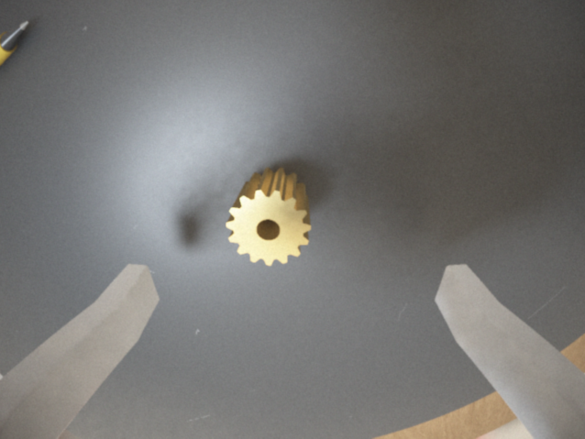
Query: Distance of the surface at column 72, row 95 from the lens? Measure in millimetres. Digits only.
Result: 82
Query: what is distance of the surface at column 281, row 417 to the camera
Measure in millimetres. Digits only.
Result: 176
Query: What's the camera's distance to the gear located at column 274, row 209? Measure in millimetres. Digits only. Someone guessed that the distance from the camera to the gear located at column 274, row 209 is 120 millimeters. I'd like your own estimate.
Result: 77
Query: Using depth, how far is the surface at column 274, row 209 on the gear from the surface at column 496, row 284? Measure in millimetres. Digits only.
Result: 124
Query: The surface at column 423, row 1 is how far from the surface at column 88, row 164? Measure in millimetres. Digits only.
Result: 140
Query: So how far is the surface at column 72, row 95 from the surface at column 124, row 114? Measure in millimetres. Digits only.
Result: 29
